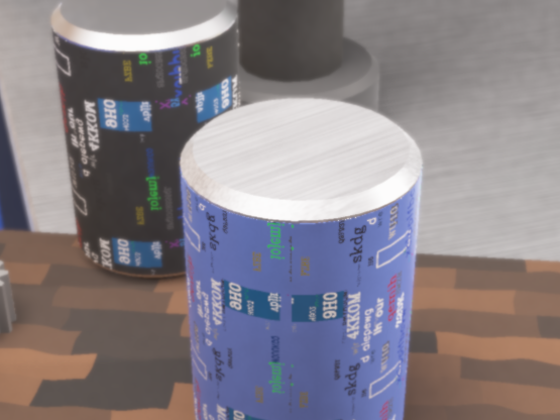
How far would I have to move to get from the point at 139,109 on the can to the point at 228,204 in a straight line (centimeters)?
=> approx. 12.2 cm
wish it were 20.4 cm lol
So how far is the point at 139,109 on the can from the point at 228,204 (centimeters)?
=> approx. 12.2 cm
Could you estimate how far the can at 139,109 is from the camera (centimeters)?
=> approx. 43.2 cm
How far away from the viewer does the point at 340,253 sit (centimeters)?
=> approx. 32.5 cm
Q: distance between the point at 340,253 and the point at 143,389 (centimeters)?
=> approx. 12.7 cm
